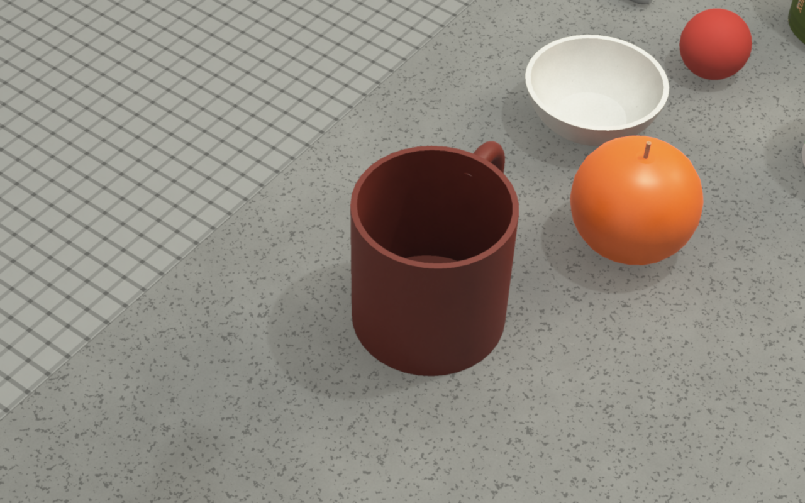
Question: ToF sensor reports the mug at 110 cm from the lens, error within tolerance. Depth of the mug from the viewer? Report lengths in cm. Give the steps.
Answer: Distance ≈ 110.0 cm, as given
Answer: 110.0 cm
